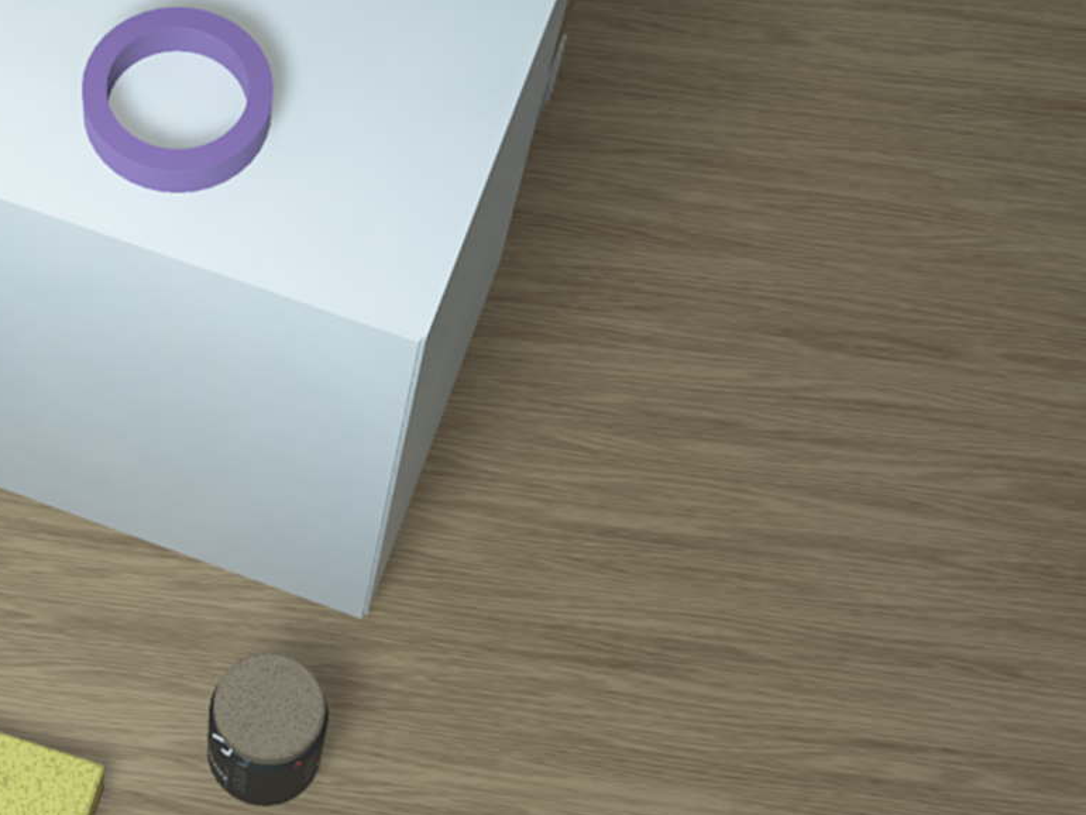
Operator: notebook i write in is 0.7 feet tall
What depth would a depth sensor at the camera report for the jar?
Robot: 5 feet
